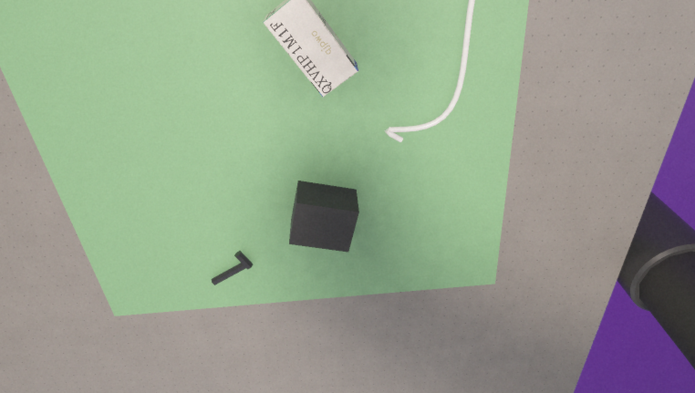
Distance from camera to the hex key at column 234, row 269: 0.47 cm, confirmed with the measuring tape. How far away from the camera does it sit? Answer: About 0.47 meters, going by the photo. Is 0.47 cm a typo?
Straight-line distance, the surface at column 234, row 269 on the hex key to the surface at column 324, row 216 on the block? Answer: About 0.12 meters
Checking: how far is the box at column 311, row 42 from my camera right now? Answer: About 0.34 meters
